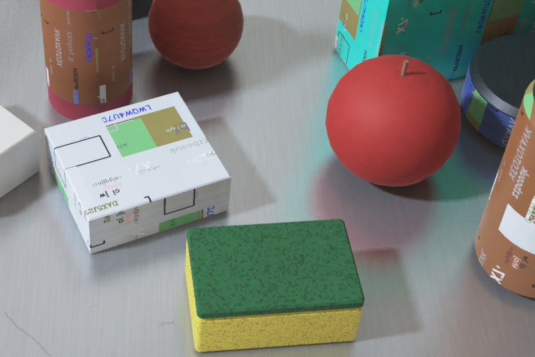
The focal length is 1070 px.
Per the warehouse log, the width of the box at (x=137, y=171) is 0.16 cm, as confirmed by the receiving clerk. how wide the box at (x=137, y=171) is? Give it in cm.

I think there's been a mix-up: it looks like 9 cm, not 0.16 cm.

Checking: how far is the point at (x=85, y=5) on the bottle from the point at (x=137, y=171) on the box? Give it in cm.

Roughly 9.8 cm

